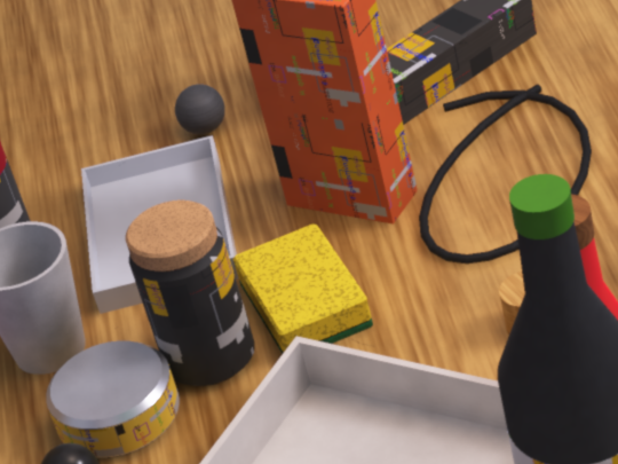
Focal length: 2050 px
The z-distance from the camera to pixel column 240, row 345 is 138.8 cm.
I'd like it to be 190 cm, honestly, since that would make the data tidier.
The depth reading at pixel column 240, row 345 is 138.8 cm.
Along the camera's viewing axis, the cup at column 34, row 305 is 139.8 cm out.
